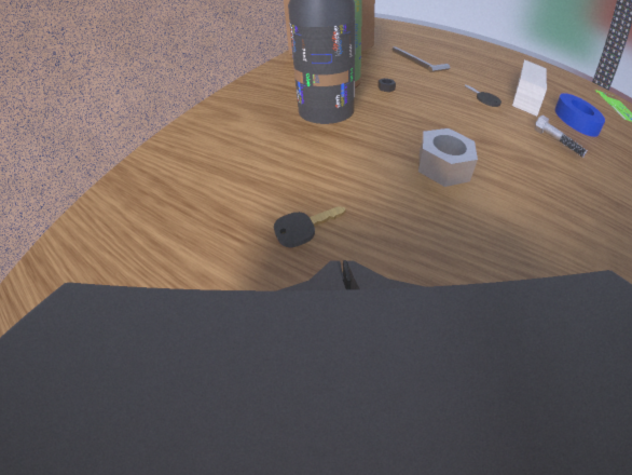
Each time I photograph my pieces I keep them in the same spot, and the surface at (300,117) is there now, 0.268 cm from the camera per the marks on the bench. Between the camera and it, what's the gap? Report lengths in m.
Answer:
I think there's been a mix-up: it looks like 0.268m, not 0.268 cm.
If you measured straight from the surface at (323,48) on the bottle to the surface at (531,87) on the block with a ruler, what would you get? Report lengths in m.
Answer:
0.222m.
